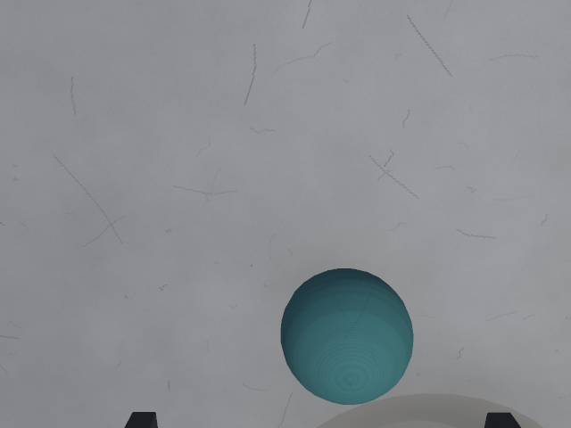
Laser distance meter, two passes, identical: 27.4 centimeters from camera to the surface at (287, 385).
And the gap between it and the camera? That's 27.4 centimeters.
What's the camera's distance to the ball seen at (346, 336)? It's 18.7 centimeters away.
